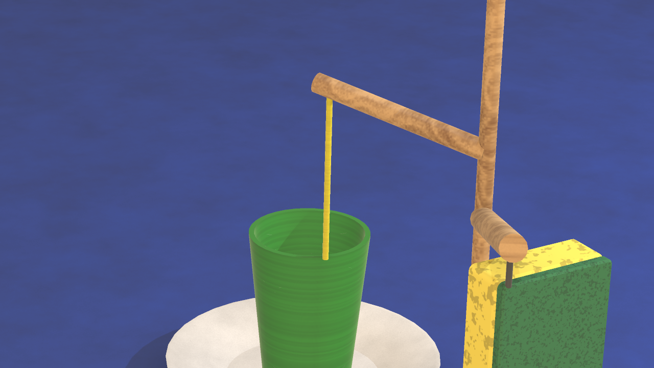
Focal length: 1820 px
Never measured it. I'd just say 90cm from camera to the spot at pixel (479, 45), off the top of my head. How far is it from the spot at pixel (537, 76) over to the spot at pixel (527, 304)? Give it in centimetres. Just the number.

106

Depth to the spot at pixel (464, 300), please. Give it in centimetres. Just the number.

138

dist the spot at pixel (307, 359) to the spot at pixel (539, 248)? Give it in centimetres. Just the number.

21

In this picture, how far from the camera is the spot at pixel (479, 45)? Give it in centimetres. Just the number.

196

